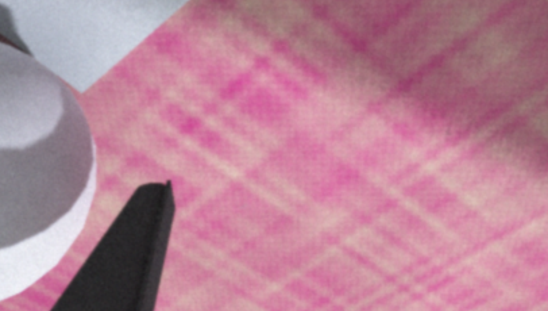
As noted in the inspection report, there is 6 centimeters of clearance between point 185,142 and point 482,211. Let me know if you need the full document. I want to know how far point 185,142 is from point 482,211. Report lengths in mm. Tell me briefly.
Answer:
60mm
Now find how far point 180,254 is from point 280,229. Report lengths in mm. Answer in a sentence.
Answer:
I get 23mm.
